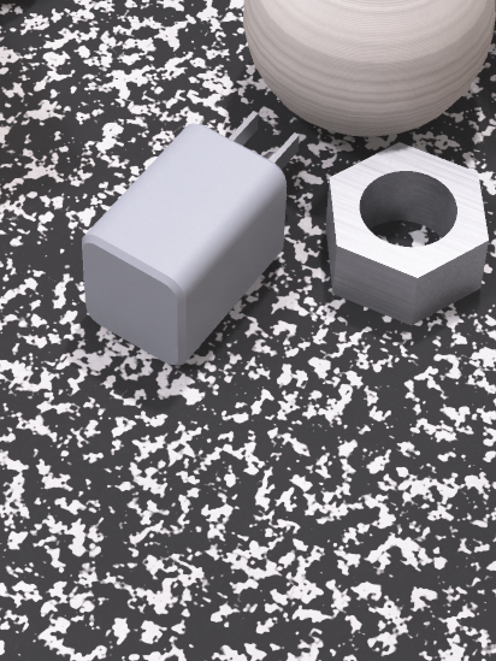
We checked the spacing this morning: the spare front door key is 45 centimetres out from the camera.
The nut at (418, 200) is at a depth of 59.9 centimetres.
